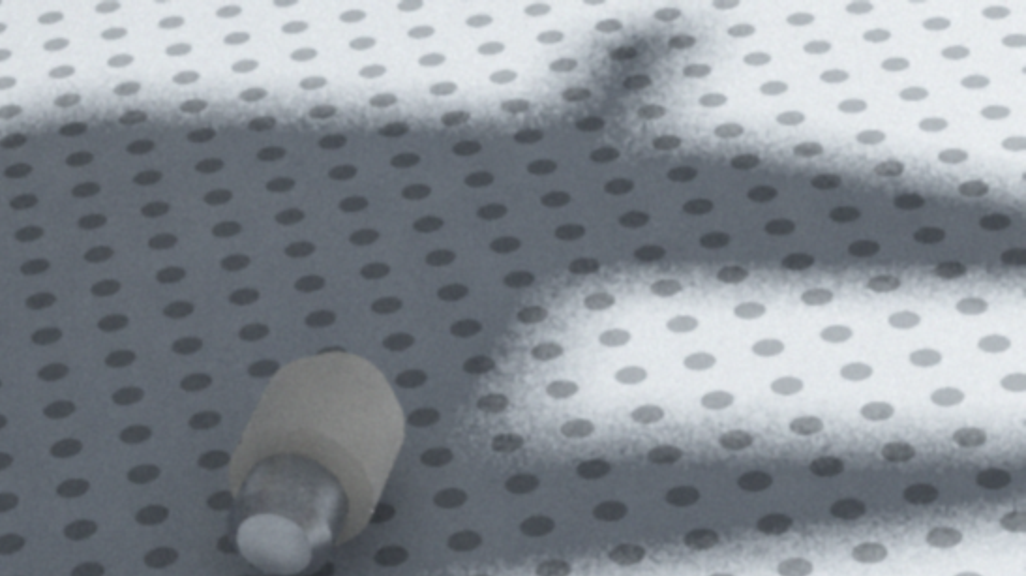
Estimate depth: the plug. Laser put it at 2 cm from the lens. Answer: About 50.2 cm, going by the photo. Is 2 cm a typo?
